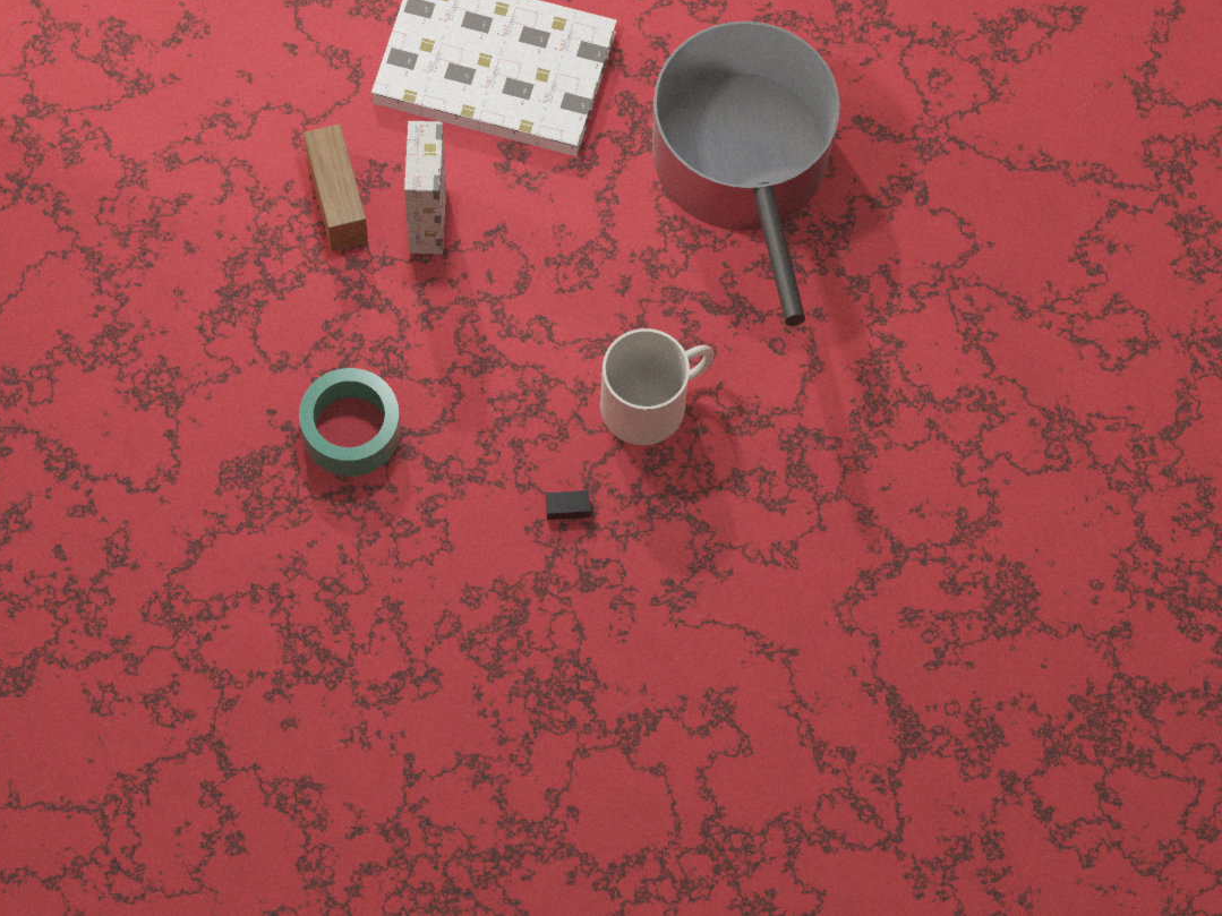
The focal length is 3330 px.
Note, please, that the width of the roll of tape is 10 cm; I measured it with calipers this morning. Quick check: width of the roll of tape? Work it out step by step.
Actual size = 10.0 cm (given)
Answer: 10.0 cm
